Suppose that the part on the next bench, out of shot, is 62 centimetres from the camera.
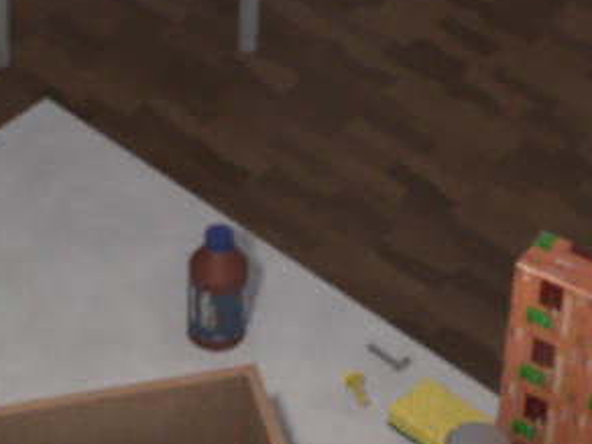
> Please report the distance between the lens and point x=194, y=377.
295 centimetres, roughly.
